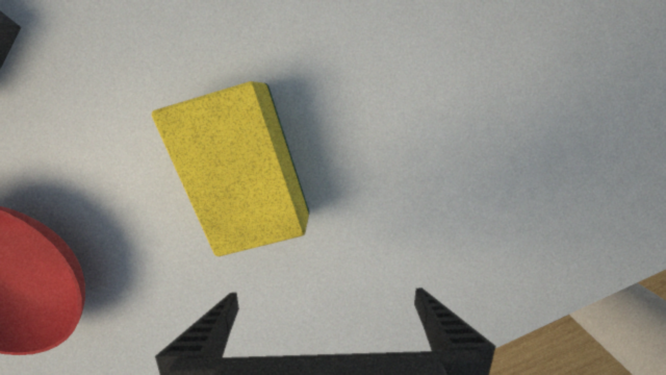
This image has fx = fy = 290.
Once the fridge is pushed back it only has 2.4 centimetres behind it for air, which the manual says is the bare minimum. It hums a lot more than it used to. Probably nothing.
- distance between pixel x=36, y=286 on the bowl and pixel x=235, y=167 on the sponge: 23 centimetres
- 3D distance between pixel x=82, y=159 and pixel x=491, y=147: 31 centimetres
